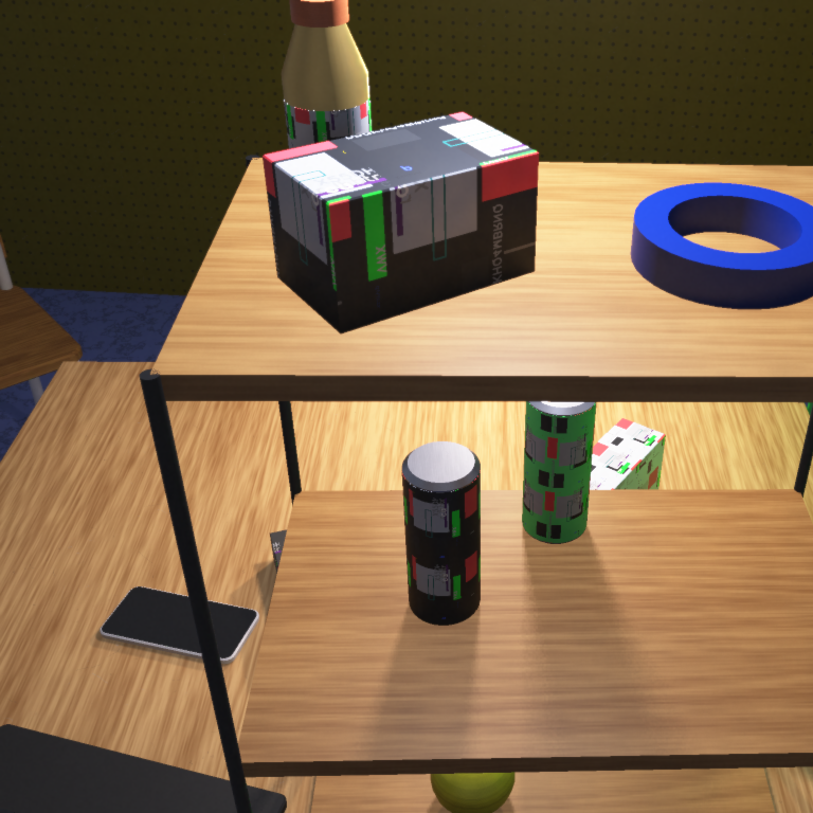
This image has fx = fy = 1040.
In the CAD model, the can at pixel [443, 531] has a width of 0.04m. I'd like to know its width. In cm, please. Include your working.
Real size ≈ 4.0 cm, as given
So the width is 4.0 cm.
